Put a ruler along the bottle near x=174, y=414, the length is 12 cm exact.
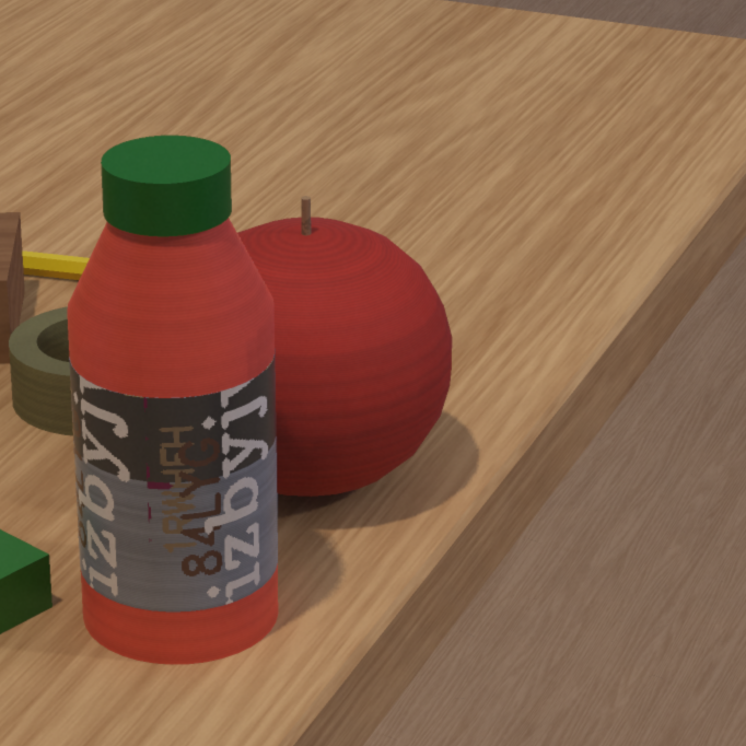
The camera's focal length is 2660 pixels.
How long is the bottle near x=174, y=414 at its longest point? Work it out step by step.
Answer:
True size = 12.0 cm, as given
No estimate is needed, so the answer is 12.0 cm.
